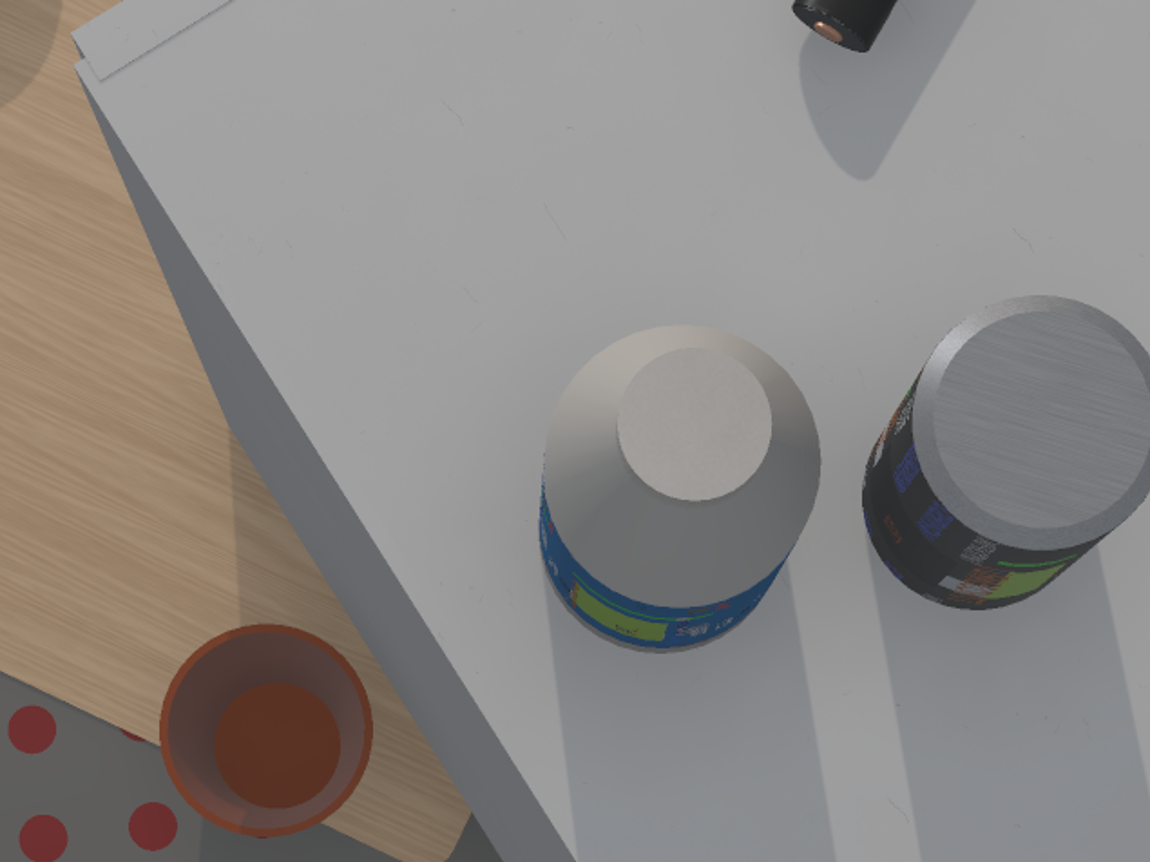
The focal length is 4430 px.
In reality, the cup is 75 mm wide.
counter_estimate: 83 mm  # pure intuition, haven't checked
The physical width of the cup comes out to 75 mm.
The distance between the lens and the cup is 1649 mm.
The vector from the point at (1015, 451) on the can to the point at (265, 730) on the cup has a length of 768 mm.
